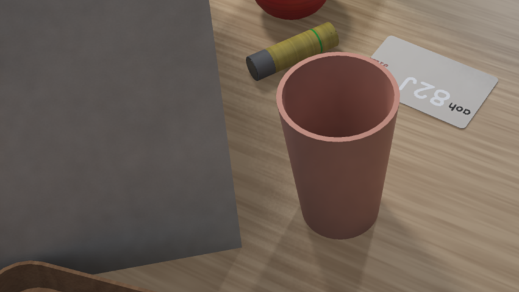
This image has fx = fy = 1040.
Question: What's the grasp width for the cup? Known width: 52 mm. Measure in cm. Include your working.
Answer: True span ≈ 5.2 cm, as given
So the width is 5.2 cm.
